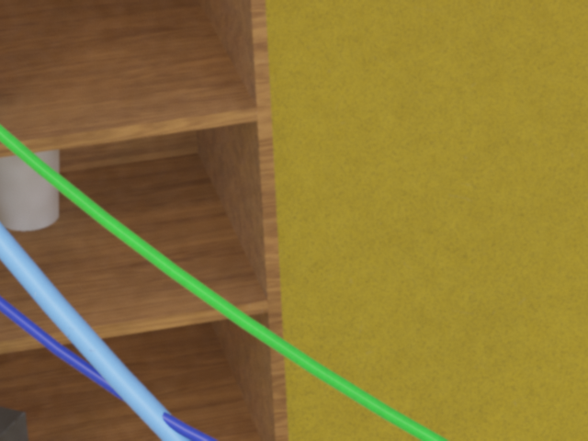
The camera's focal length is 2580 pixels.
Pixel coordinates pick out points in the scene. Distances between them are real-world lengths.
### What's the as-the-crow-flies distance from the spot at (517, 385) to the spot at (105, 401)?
71.4 cm.

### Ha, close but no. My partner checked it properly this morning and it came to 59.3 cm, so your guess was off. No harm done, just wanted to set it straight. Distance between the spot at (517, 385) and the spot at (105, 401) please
59.3 cm.

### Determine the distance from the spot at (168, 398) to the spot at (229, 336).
5.9 cm.

